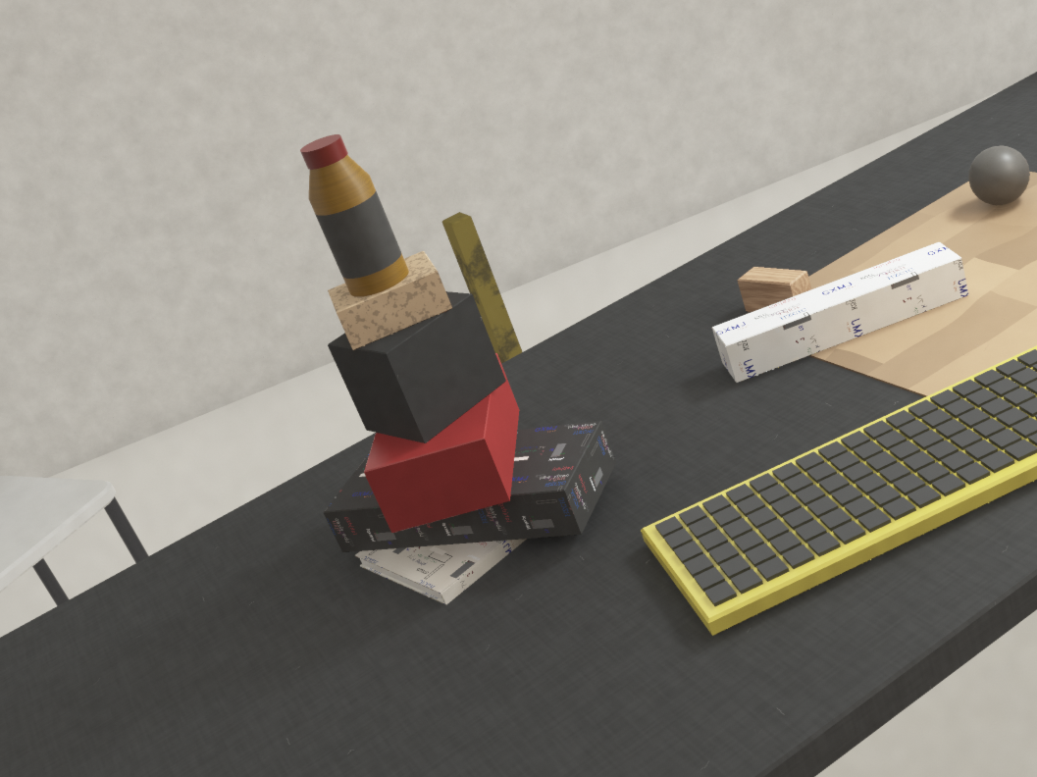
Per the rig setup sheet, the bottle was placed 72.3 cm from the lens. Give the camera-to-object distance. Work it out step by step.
Distance from the camera = 72.3 cm (from the question)
So the depth is 72.3 cm.
